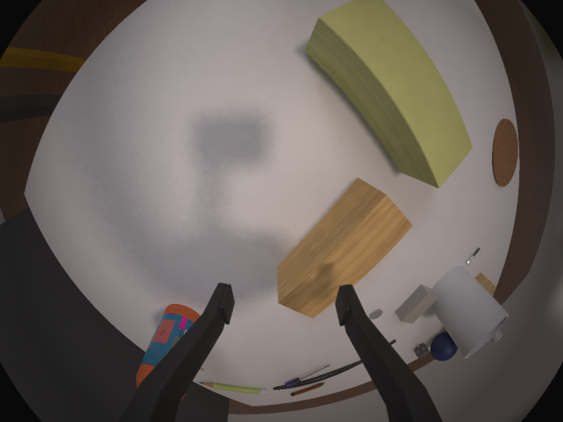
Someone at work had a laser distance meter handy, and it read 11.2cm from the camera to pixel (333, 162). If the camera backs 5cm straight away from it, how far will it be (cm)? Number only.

16.2

